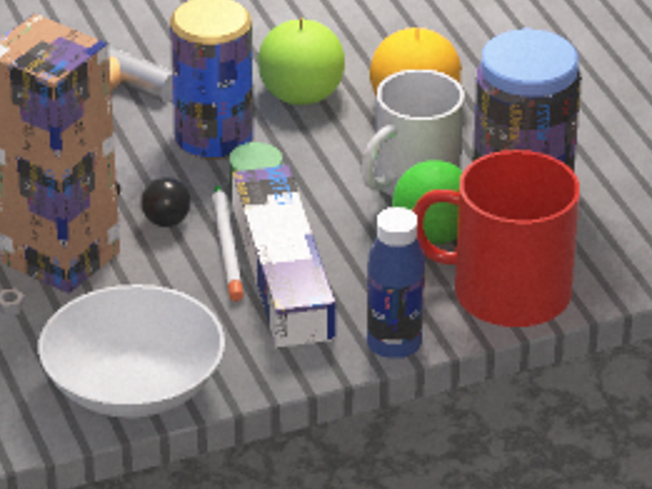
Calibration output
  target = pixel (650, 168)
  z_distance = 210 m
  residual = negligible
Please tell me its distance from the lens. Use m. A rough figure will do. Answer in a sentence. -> About 2.3 m, going by the photo. Is 210 m a typo?
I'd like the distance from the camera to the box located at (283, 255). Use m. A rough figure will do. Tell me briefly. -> About 2.2 m.
